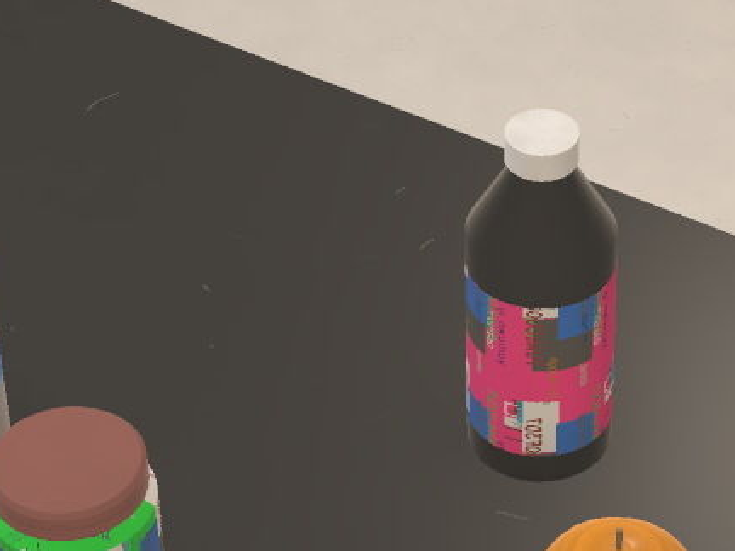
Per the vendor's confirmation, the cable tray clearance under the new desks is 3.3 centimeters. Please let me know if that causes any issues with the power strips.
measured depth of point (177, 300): 139 centimeters.
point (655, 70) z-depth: 253.3 centimeters.
